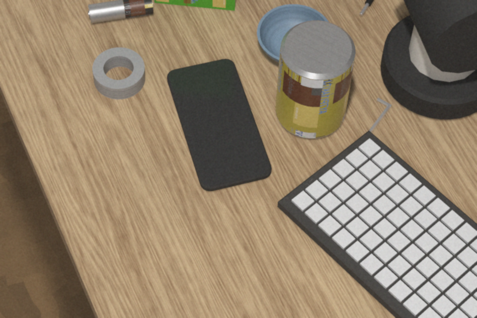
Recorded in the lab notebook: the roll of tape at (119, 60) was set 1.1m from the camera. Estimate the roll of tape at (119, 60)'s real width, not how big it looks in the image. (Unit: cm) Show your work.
Distance from the camera ≈ 110.0 cm (your figure)
Opposite edges: (93, 76), (144, 70)
Apparent size = √((144 − 93)² + (76 − 70)²) = 51 px
Focal length ≈ 1170 px
Physical size = distance from the camera × apparent size ÷ focal length = 110.0 × 51 ÷ 1170 = 4.8 cm
